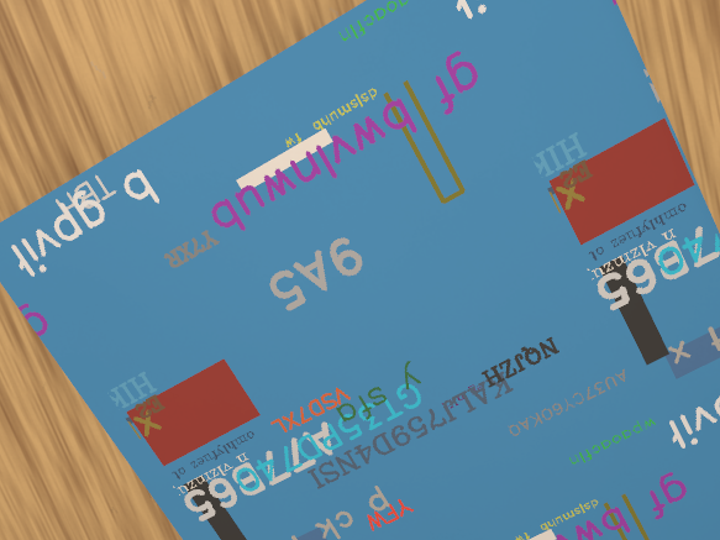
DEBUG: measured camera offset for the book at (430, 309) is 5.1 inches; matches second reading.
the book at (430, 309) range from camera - 5.1 inches.
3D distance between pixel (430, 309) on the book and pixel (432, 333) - 0.2 inches.
